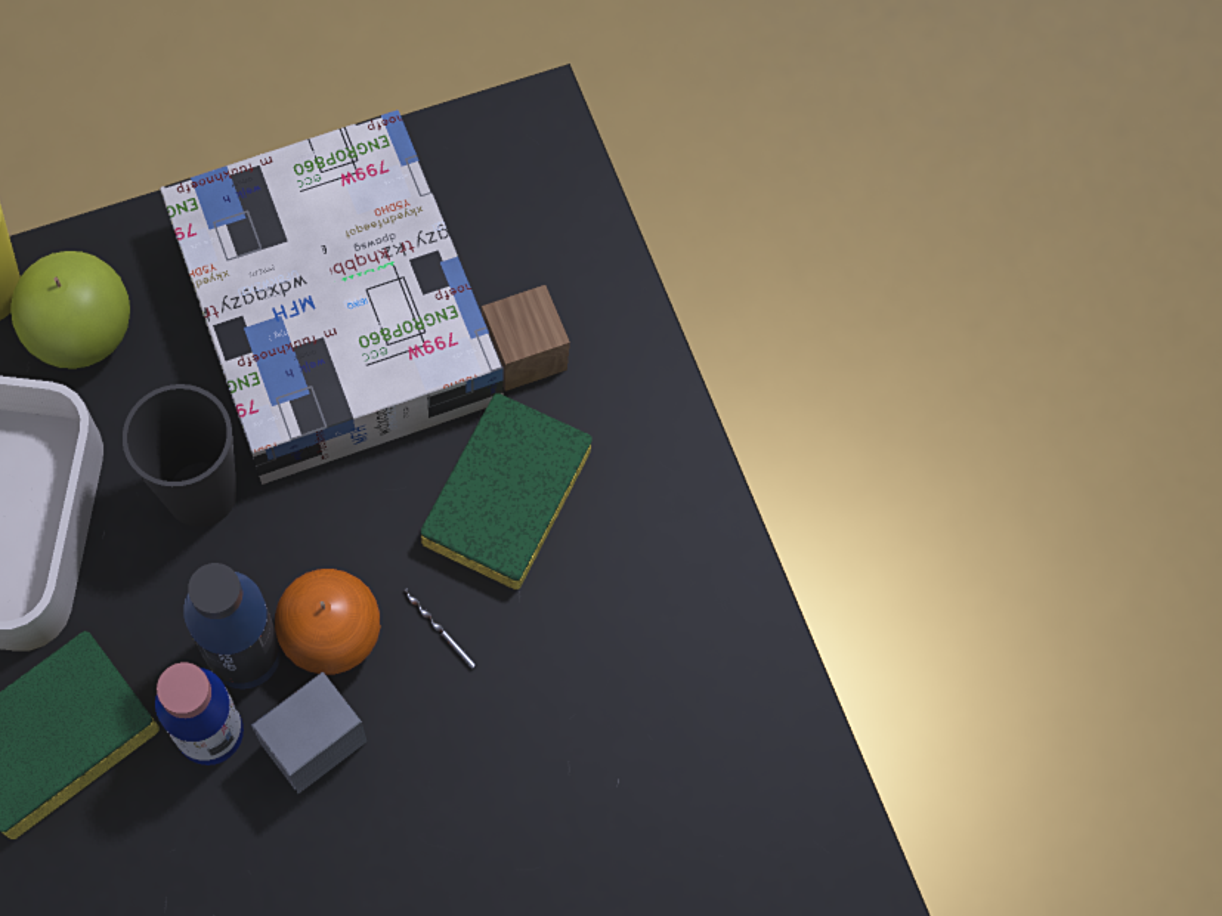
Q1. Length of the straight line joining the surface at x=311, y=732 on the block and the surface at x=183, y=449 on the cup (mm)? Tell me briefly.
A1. Just about 218 millimetres.

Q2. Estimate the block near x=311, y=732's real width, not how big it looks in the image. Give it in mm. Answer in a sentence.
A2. It measures about 56 millimetres.

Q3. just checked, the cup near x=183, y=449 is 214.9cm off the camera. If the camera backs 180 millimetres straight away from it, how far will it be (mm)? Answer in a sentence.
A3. It works out to 2329 millimetres.

